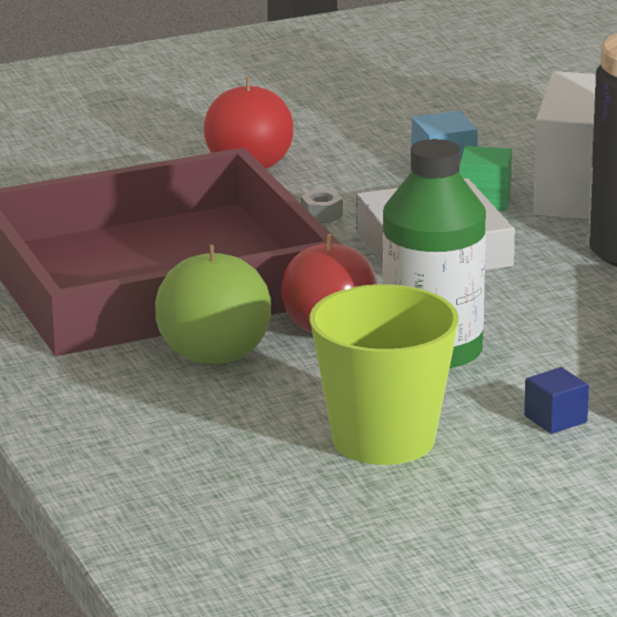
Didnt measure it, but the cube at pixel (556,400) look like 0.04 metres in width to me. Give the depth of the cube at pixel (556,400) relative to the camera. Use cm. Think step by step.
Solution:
Real span ≈ 3.7 cm
Edge pixels: (525, 399), (587, 401)
Apparent span = √((587 - 525)² + (401 - 399)²) = 62 px
Focal length ≈ 2680 px
Depth = focal length · real span / apparent span = 2680 · 3.7 / 62 = 159.9 cm
